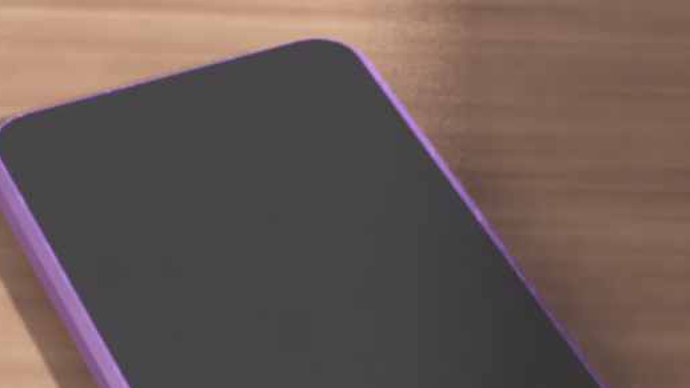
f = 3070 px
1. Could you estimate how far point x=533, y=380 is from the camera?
Measured from the camera, point x=533, y=380 is 45.9 centimeters away.
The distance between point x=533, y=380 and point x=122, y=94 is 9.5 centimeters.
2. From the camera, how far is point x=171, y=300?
The distance from the camera to point x=171, y=300 is 47.3 centimeters.
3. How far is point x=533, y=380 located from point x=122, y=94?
The vector from point x=533, y=380 to point x=122, y=94 has a length of 9.5 centimeters.
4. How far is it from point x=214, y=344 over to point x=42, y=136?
The segment joining point x=214, y=344 and point x=42, y=136 has a length of 5.8 centimeters.
